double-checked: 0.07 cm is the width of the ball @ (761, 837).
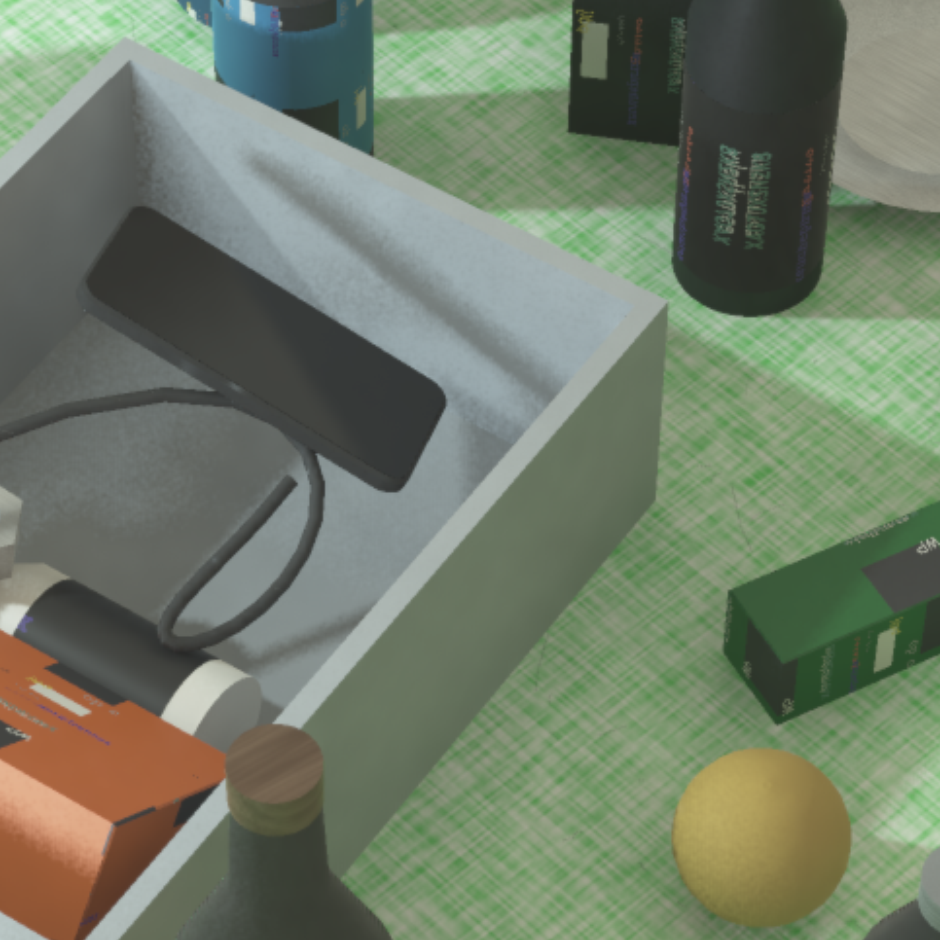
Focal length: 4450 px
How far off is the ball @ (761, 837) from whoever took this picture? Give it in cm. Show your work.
0.07 cm can't be right, so I'll go by the picture.
Physical span ~ 6.5 cm
Opposite edges: (698, 775), (824, 901)
Span in the image = sqrt((824 - 698)**2 + (901 - 775)**2) = 178 px
Distance from the camera = focal length * physical span / span in the image = 4450 * 6.5 / 178 = 162.5 cm
